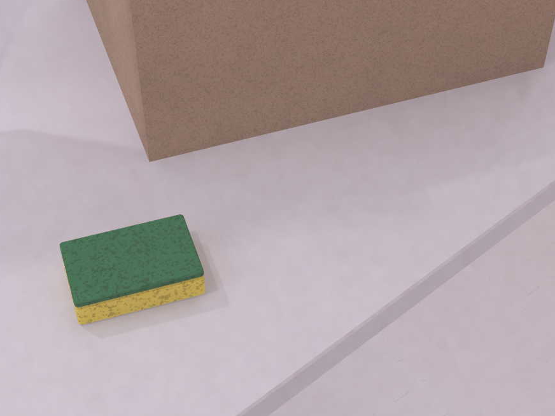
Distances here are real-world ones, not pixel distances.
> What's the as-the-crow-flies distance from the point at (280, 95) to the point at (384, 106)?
Approximately 0.113 m
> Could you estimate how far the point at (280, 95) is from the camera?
Approximately 0.948 m
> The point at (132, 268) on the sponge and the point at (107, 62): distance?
Approximately 0.3 m
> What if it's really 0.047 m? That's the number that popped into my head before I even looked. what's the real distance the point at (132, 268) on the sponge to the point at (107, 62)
Approximately 0.3 m
